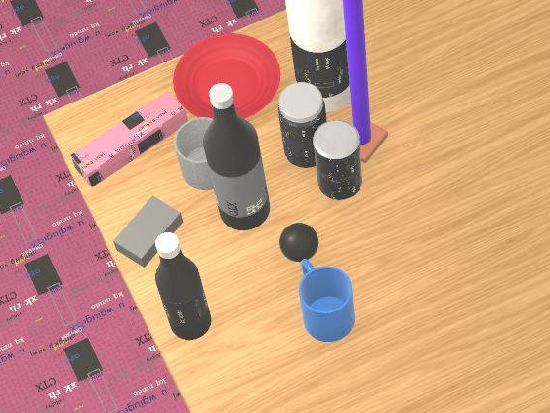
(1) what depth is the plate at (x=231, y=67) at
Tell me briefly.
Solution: Approximately 2.48m.
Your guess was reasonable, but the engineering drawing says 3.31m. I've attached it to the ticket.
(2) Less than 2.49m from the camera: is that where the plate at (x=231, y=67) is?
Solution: No
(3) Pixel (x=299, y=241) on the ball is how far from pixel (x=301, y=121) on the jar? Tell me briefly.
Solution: Straight line: 0.23m.
